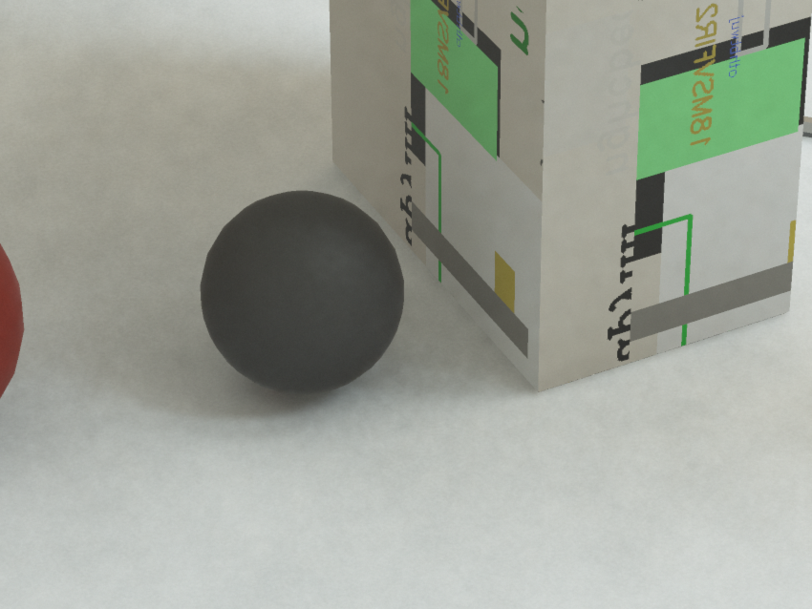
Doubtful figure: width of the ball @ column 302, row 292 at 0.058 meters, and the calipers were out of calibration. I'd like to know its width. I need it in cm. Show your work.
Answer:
Distance from the camera ≈ 71.1 cm
Edge pixels: (201, 292), (403, 292)
Size in the image = 403 − 201 = 202 px
Focal length ≈ 3420 px
Actual size = distance from the camera × size in the image / focal length = 71.1 × 202 / 3420 = 4.2 cm
